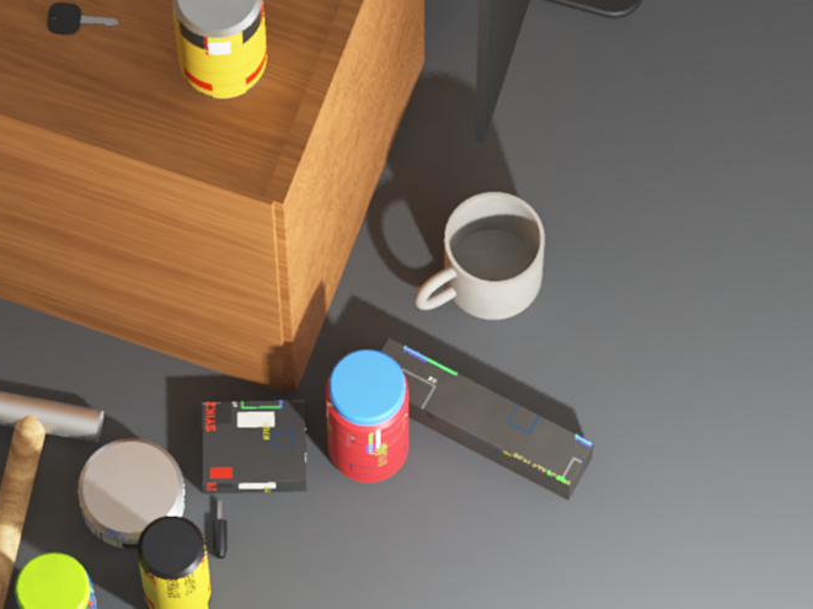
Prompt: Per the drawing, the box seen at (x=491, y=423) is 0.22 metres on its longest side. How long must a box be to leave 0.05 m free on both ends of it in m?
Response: 0.32 m.

